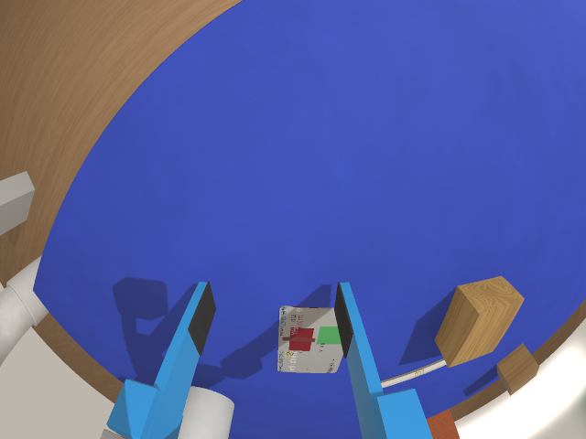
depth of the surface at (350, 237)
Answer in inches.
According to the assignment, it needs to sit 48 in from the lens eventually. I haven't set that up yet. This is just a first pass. roughly 5.1 in
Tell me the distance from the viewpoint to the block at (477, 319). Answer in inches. roughly 4.5 in
